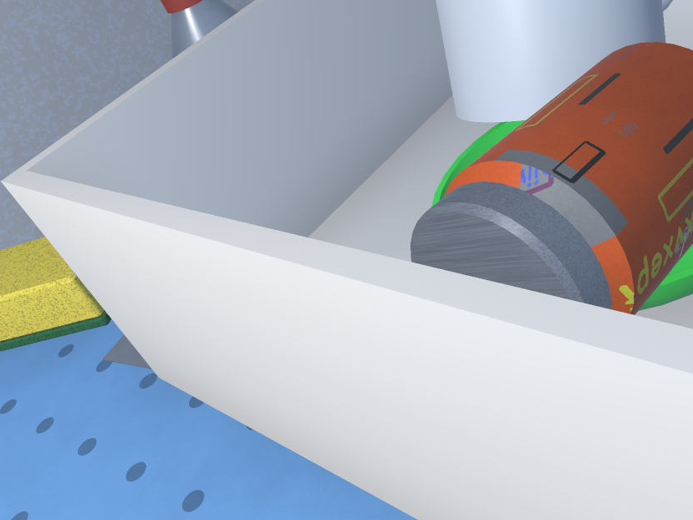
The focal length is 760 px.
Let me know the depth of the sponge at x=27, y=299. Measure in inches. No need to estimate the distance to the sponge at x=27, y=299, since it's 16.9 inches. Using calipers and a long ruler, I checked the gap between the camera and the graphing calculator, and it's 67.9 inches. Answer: 16.9
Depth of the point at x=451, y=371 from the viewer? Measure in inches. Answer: 6.4
